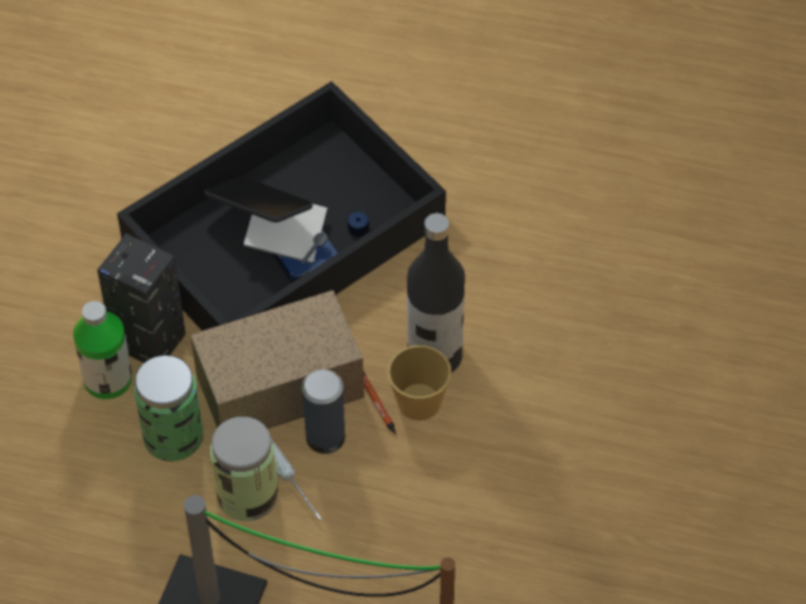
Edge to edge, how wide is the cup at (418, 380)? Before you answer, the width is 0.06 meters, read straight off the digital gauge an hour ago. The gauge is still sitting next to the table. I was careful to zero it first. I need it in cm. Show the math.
Real size = 6.0 cm (your figure)
No estimate is needed, so the answer is 6.0 cm.
